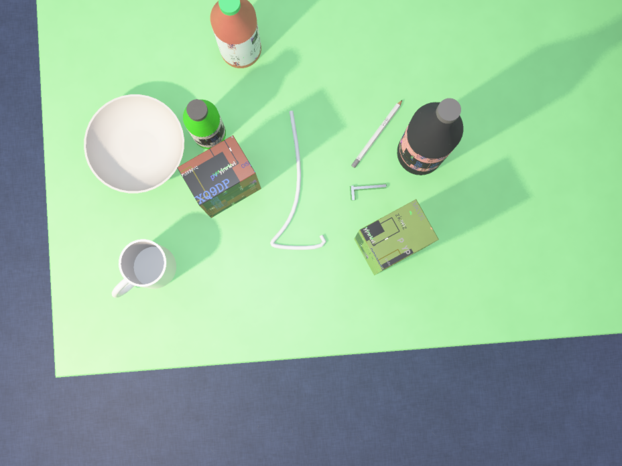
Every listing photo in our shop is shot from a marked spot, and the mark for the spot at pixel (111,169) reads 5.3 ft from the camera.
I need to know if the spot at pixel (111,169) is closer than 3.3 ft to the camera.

no

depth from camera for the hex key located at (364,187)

approximately 5.3 ft

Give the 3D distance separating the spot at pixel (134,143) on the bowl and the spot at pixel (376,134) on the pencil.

approximately 1.5 ft

